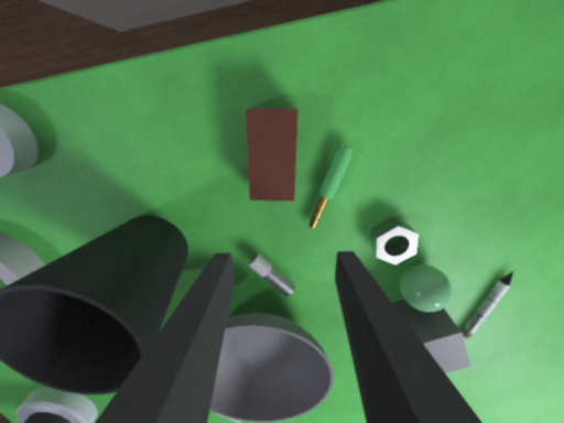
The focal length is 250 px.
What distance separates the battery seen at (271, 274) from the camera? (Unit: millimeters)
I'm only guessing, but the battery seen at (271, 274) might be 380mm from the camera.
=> 224
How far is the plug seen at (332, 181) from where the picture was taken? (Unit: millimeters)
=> 188
